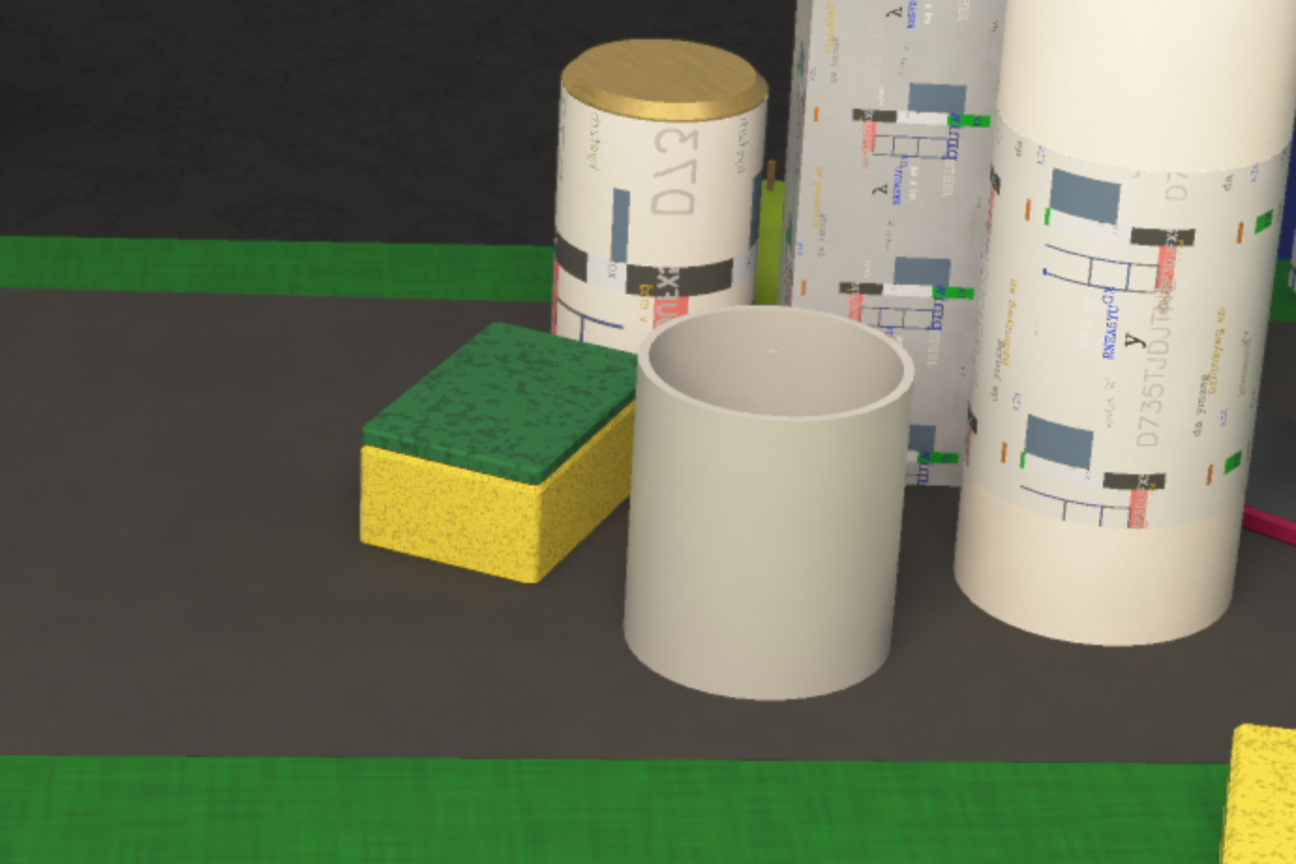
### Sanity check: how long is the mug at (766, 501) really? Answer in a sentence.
Along its longest axis, the mug at (766, 501) measures 12.1 cm.

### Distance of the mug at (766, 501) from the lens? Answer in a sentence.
Relative to the camera, the mug at (766, 501) sits at a depth of 110.2 cm.

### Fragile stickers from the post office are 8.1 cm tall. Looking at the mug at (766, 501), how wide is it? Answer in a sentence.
The width across the mug at (766, 501) works out to 7.8 cm.

